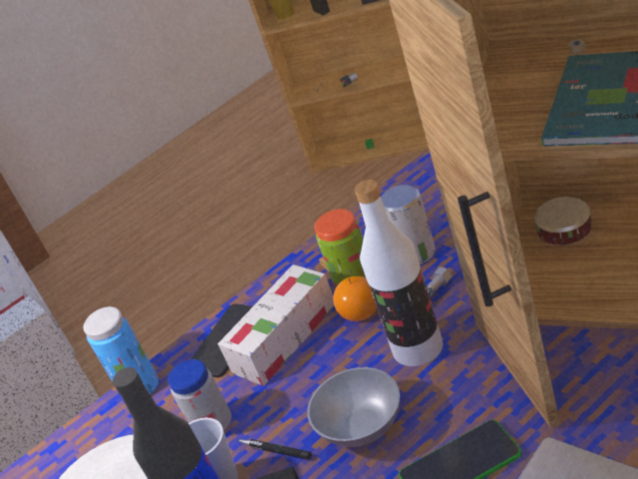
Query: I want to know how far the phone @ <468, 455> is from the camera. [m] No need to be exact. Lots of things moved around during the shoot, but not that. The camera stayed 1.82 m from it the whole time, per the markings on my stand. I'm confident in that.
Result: 1.82 m
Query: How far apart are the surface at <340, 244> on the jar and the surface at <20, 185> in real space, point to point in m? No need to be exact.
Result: Around 3.51 m
